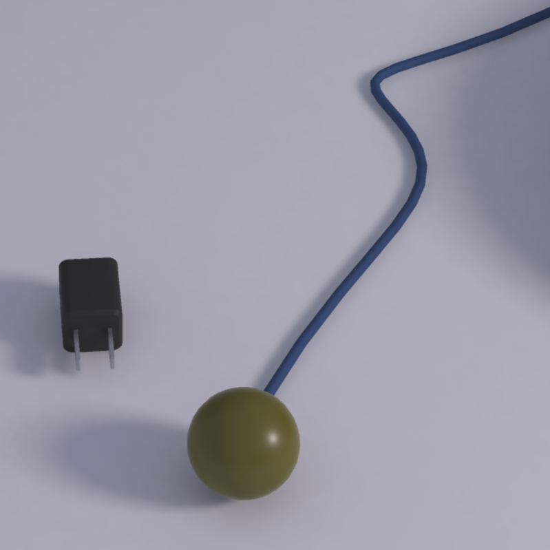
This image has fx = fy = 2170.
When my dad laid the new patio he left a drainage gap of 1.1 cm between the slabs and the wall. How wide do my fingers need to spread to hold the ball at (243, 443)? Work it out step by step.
Distance: about 75.5 cm
Edges: (187, 443), (299, 443)
Apparent size = 299 - 187 = 112 px
Real size = distance * apparent size / focal length = 75.5 * 112 / 2170 = 3.9 cm
